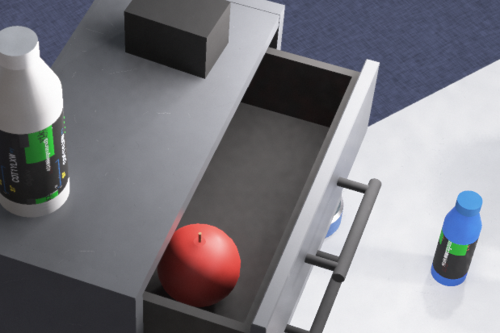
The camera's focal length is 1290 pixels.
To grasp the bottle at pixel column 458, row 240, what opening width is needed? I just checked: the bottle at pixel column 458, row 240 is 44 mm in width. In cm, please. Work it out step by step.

Real size = 4.4 cm (as stated)
Answer: 4.4 cm
